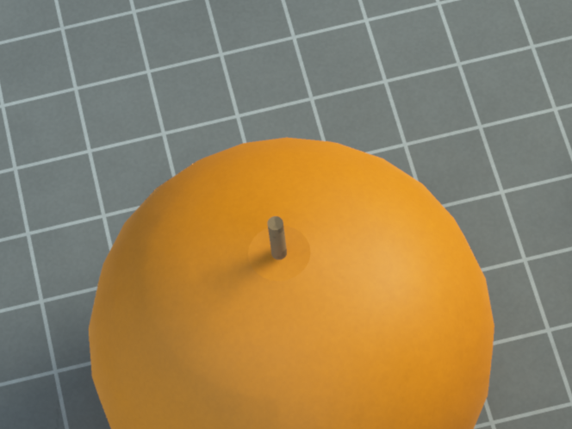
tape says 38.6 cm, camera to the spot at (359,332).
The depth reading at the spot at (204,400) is 38.8 cm.
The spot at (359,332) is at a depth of 38.6 cm.
